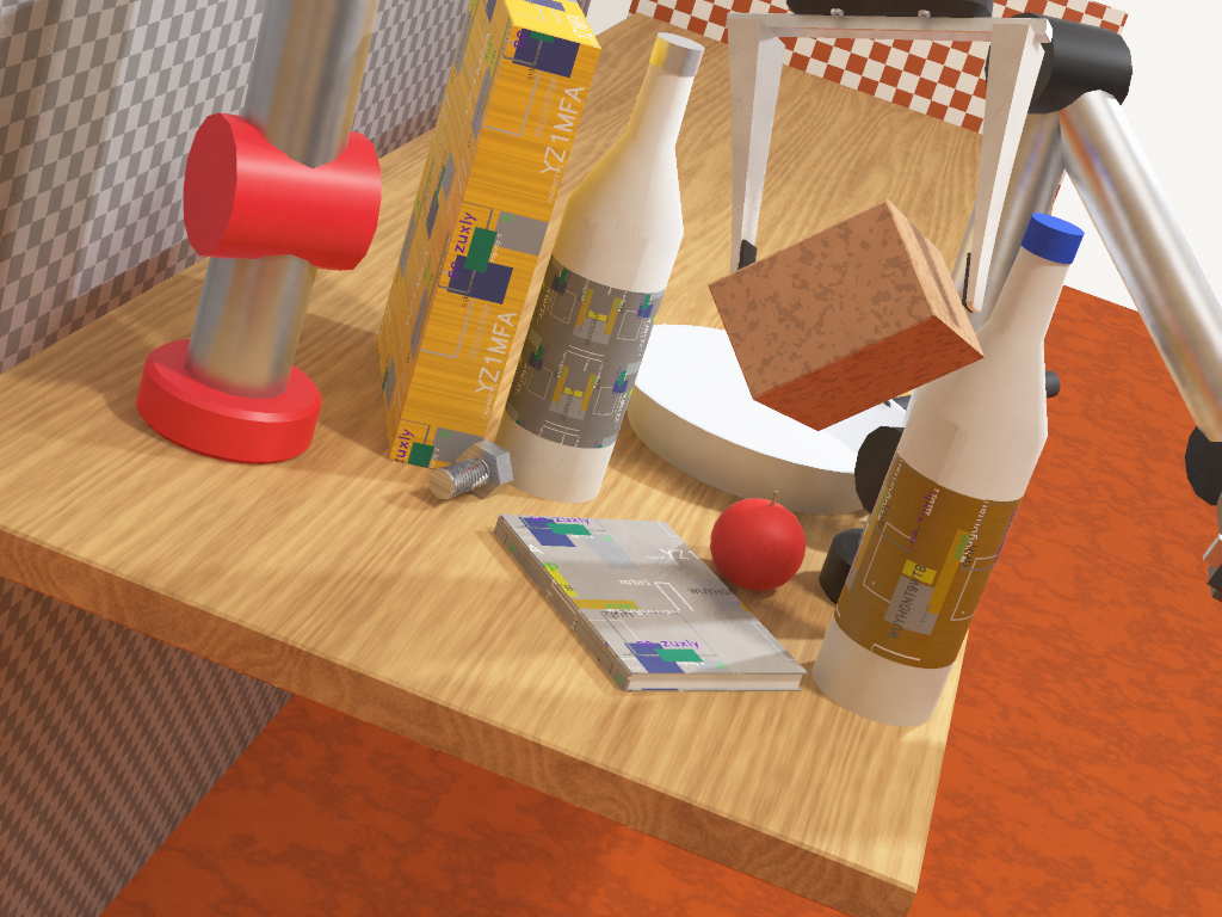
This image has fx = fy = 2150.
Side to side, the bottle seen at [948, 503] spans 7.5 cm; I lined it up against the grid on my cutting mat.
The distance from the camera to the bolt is 134.4 cm.
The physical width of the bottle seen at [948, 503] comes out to 7.5 cm.
